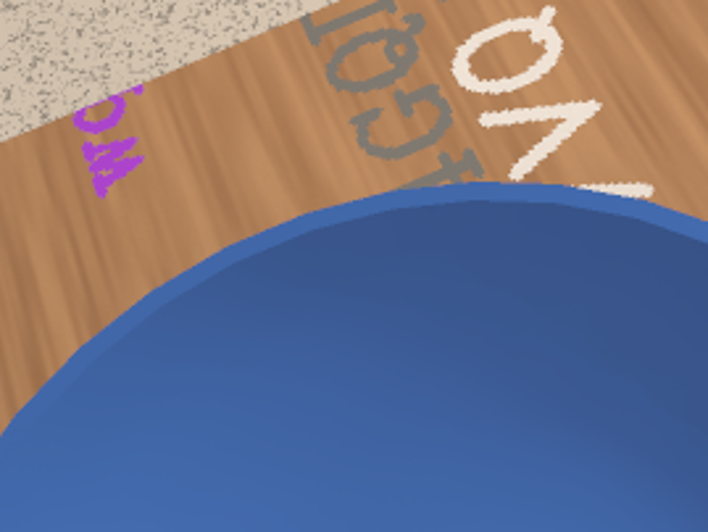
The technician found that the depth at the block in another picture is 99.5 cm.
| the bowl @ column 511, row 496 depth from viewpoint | 19.5 cm. |
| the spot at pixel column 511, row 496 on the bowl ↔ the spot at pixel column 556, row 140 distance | 6.3 cm. |
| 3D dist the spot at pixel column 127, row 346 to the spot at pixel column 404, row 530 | 4.5 cm. |
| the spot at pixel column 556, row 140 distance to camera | 22.9 cm. |
